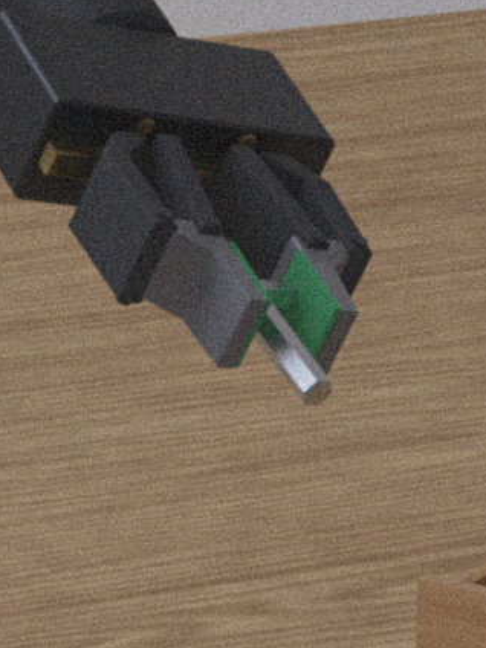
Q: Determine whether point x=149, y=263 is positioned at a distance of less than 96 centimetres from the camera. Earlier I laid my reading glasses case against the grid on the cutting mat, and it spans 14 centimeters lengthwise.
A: No.
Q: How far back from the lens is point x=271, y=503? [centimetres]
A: Point x=271, y=503 sits 439 centimetres from the camera.
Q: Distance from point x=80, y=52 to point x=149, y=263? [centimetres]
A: Point x=149, y=263 and point x=80, y=52 are 8.1 centimetres apart.
